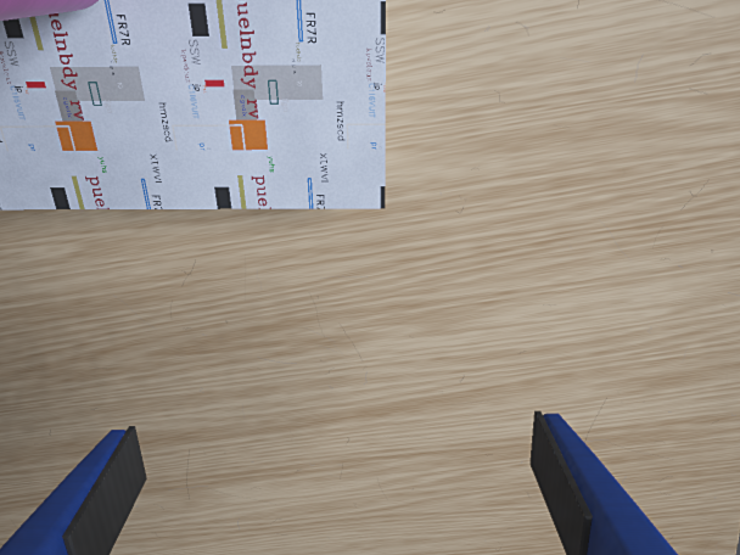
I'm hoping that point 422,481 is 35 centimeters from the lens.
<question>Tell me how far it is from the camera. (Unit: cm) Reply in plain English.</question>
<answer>About 30.3 centimeters from the camera.</answer>
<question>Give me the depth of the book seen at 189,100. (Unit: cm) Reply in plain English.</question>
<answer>Depth: 17.8 centimeters.</answer>
